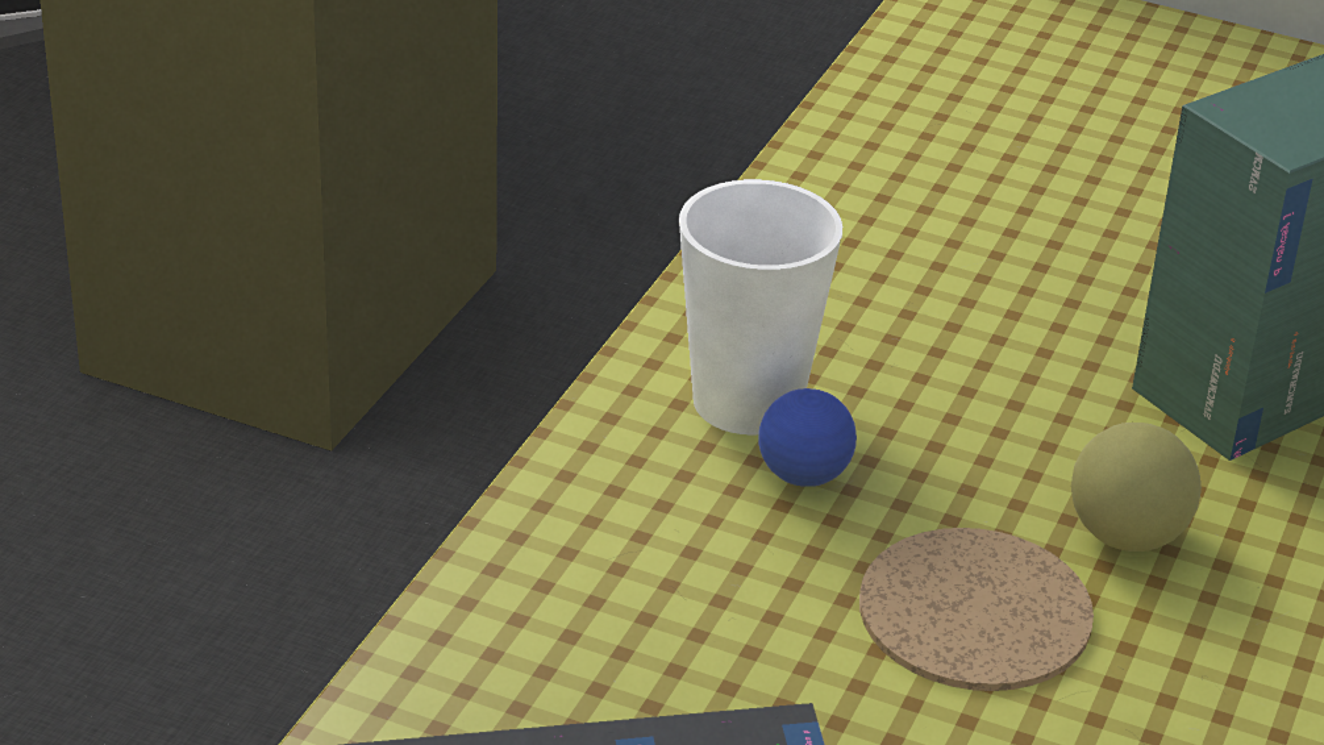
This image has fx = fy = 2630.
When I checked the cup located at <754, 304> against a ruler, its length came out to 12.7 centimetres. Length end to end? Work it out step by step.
Actual size ~ 12.7 cm (from the question)
No estimate is needed, so the answer is 12.7 cm.
